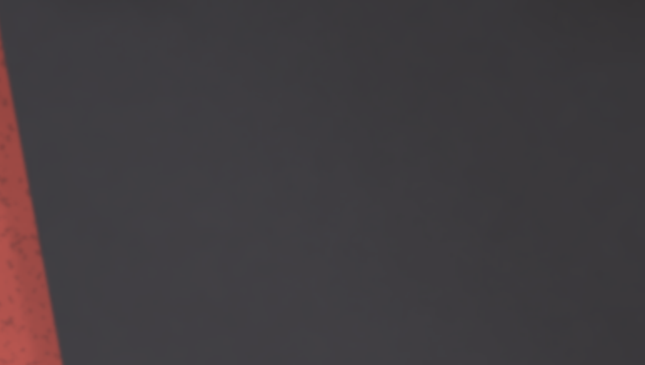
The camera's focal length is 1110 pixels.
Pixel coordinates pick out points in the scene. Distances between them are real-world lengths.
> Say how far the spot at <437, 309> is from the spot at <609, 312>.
22 millimetres
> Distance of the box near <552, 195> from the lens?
139 millimetres
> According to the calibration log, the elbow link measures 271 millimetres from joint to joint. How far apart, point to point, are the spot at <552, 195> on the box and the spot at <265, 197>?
36 millimetres
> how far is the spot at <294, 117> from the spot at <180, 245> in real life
23 millimetres
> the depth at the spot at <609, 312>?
145 millimetres
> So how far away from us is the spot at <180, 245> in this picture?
144 millimetres
